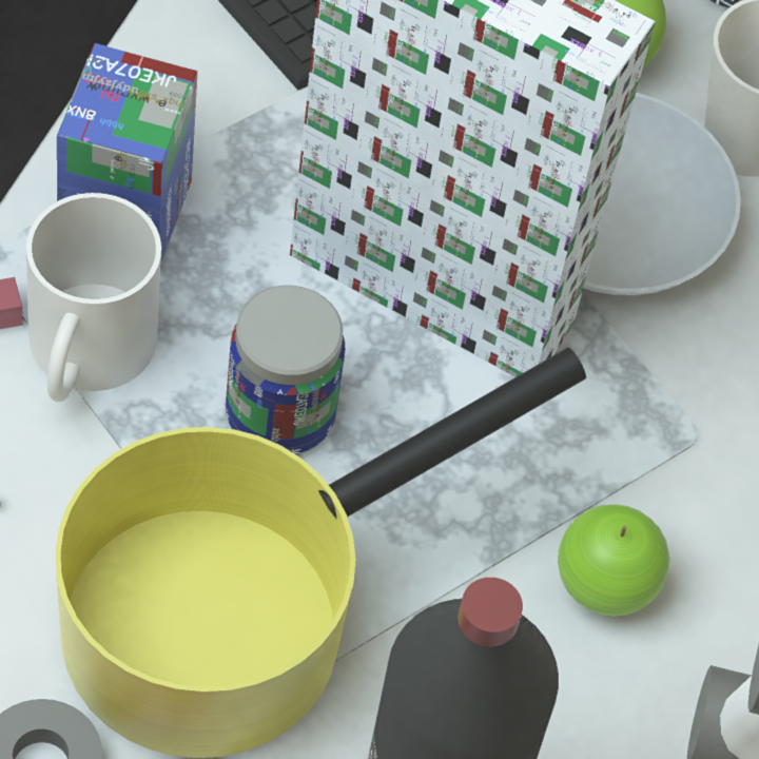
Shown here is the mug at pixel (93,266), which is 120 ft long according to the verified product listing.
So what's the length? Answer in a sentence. Roughly 0.4 ft. The 120 ft figure must have the wrong number or unit.
